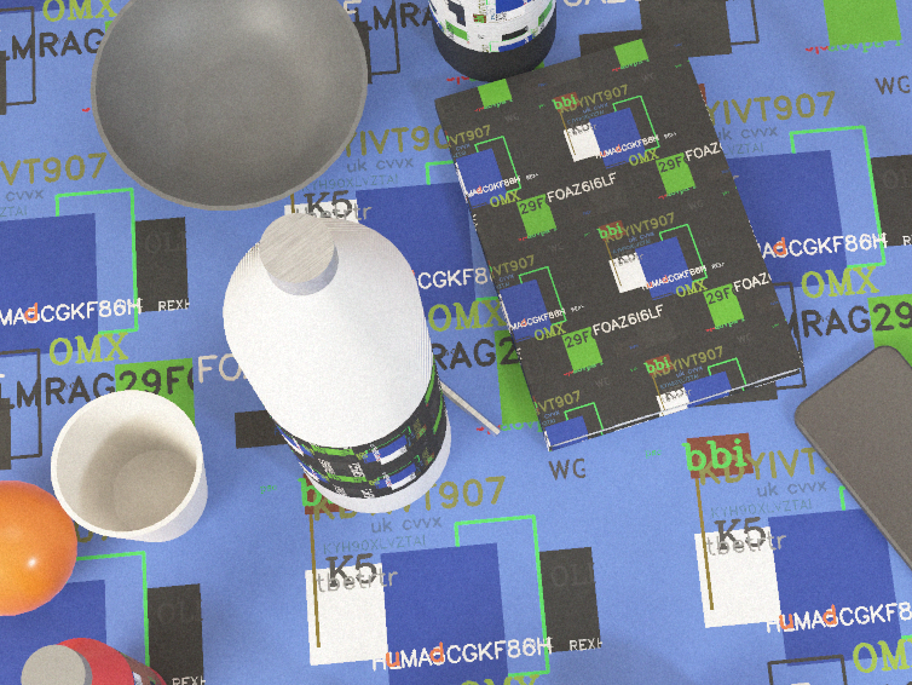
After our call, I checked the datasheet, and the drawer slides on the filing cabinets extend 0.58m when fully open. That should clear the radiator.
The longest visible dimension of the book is 0.226m.
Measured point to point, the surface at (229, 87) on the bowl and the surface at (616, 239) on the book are 0.254m apart.
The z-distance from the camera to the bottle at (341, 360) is 0.746m.
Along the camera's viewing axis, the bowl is 1.051m out.
